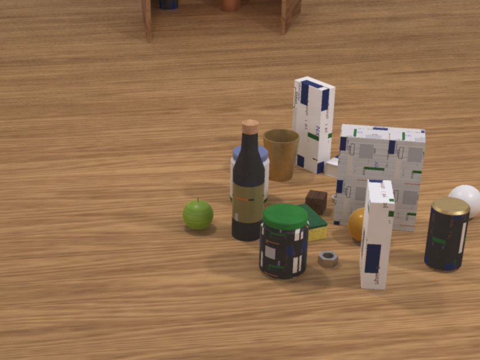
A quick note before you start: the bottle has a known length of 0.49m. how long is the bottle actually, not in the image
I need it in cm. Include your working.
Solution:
Physical size: about 49.0 cm (from the question)
So the length is 49.0 cm.
